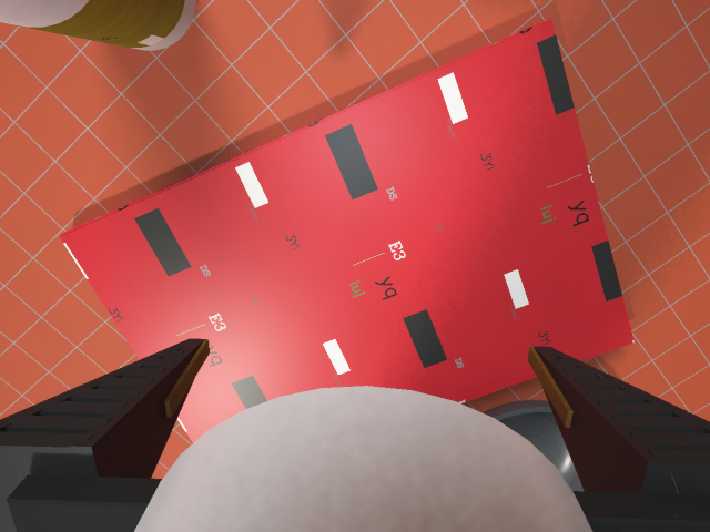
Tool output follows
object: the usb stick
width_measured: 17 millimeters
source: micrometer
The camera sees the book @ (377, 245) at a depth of 227 millimeters.
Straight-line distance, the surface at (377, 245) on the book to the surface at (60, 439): 162 millimeters.
